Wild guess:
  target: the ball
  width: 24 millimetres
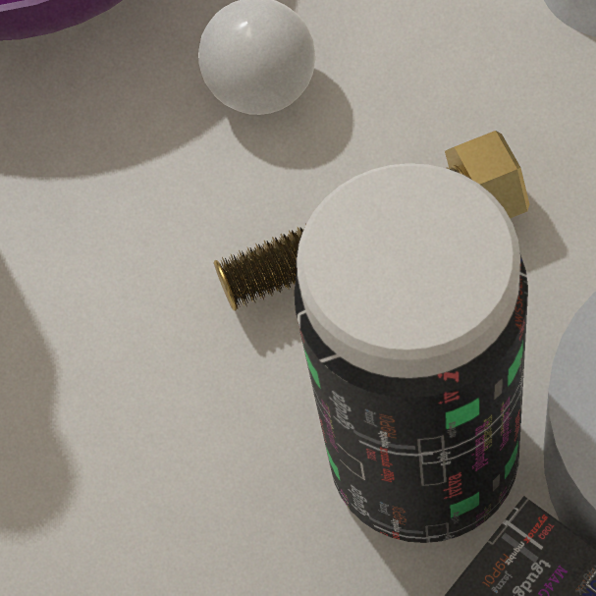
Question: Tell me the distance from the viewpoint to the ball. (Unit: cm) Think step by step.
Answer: Actual span ≈ 4.2 cm
Edges: (204, 29), (308, 81)
Span in the image = sqrt((308 - 204)^2 + (81 - 29)^2) = 116 px
Focal length ≈ 1610 px
Distance = focal length * actual span / span in the image = 1610 * 4.2 / 116 = 58.3 cm
